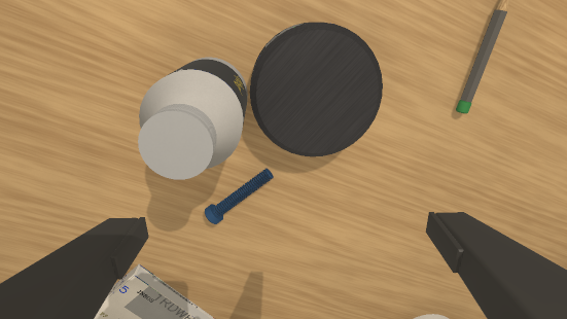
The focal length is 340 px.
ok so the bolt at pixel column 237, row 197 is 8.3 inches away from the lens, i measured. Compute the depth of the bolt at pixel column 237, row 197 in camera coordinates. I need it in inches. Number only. 8.3
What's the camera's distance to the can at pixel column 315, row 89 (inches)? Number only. 6.7
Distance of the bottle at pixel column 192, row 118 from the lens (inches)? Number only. 4.4
